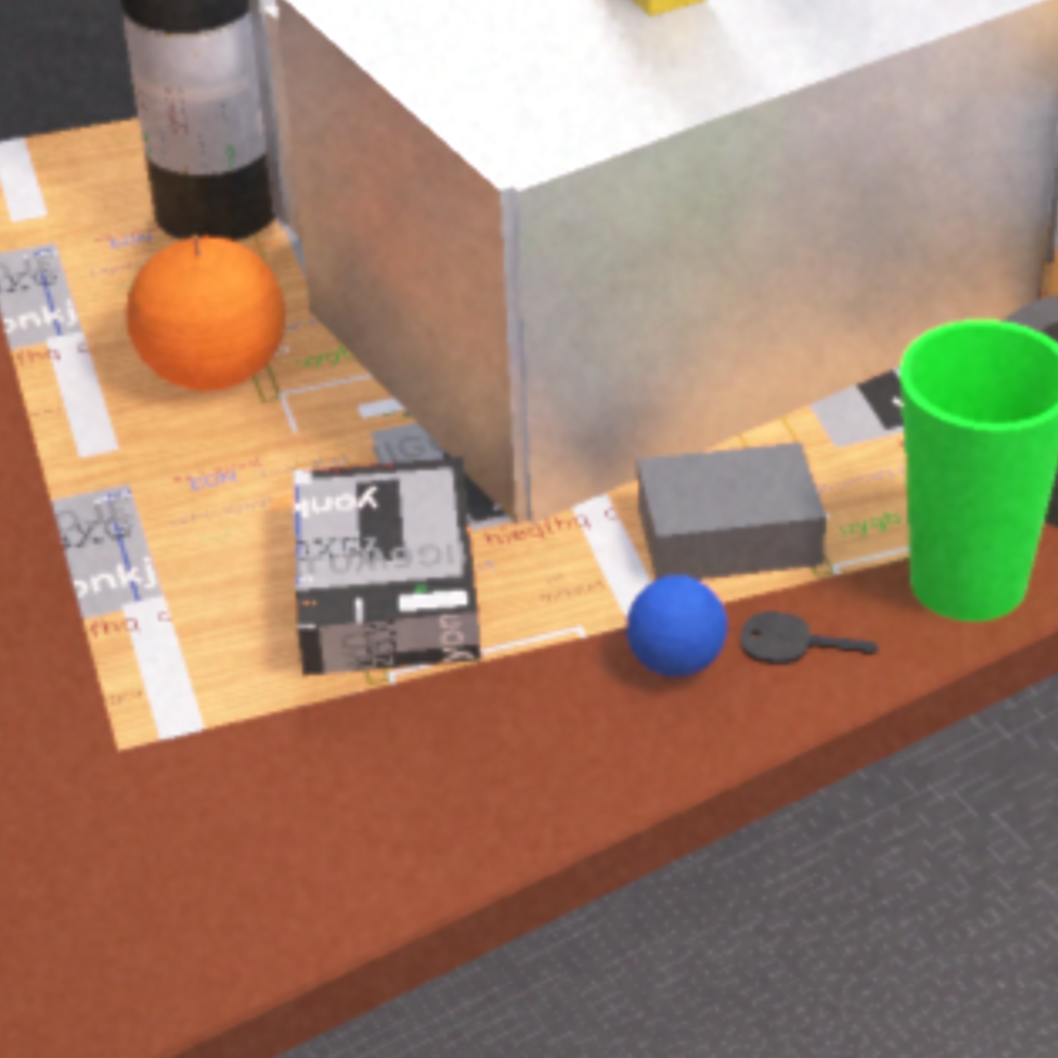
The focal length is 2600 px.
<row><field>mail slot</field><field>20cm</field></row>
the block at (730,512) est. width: 7cm
